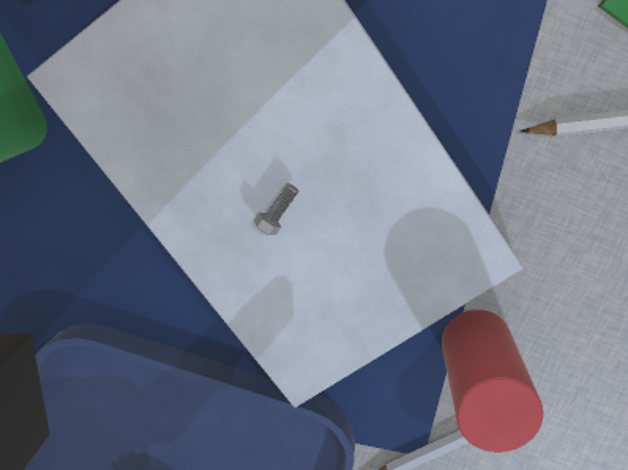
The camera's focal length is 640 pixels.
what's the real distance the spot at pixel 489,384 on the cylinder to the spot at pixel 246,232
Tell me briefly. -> Around 5.9 inches, point to point.
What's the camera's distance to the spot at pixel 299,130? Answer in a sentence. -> It's roughly 13.2 inches from the lens.
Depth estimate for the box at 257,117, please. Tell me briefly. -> About 13.2 inches.
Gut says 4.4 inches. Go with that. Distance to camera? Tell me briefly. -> 13.2 inches or so.
